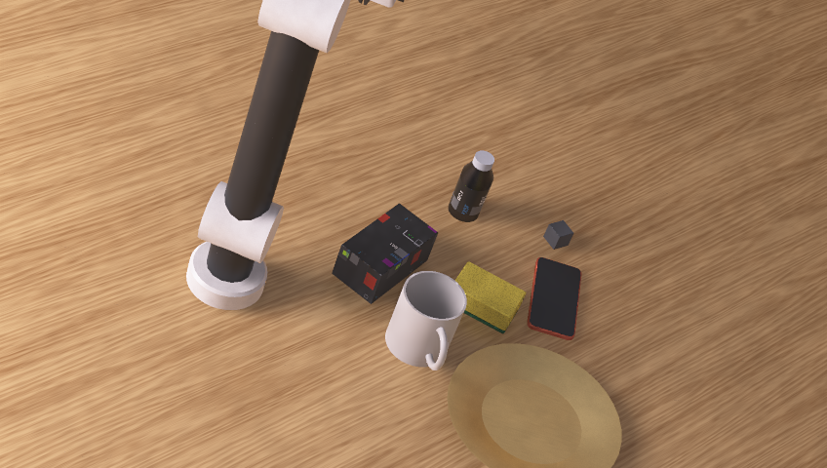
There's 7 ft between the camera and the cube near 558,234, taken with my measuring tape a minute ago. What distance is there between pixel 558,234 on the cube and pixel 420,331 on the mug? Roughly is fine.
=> 1 ft
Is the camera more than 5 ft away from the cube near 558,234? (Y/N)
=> Y
